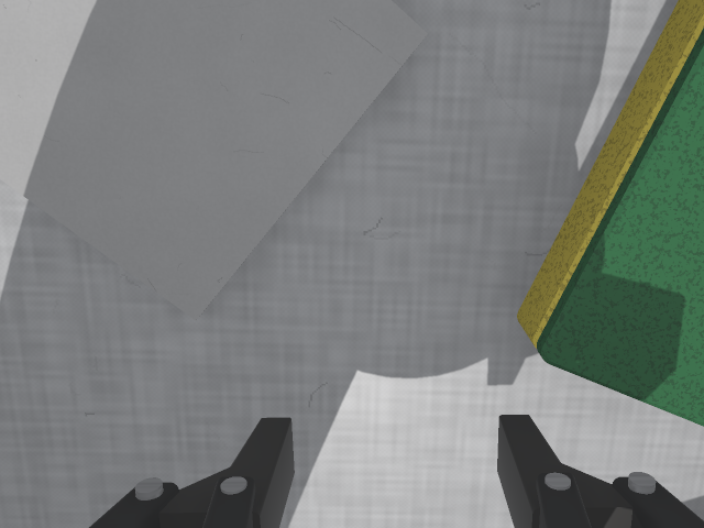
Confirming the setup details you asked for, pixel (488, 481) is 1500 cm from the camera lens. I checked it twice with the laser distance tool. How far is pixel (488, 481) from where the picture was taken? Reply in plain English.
I think there's been a mix-up: it looks like 16.6 cm, not 1500 cm.

